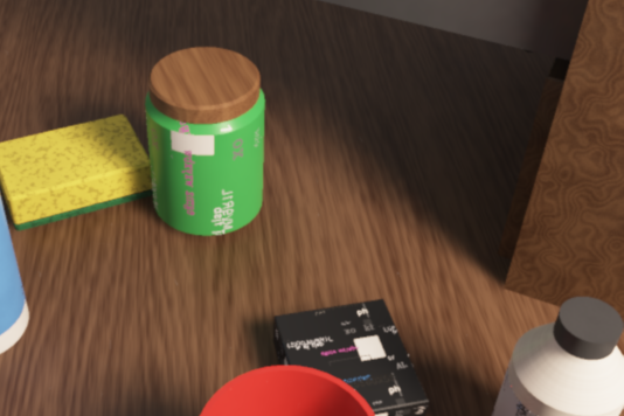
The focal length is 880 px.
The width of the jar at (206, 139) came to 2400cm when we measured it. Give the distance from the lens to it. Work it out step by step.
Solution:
2400cm can't be right, so I'll go by the picture.
True size ≈ 7.9 cm
Edge pixels: (148, 141), (263, 141)
Size in pixels = 263 − 148 = 115 px
Distance = focal length × true size ÷ size in pixels = 880 × 7.9 ÷ 115 = 60.5 cm
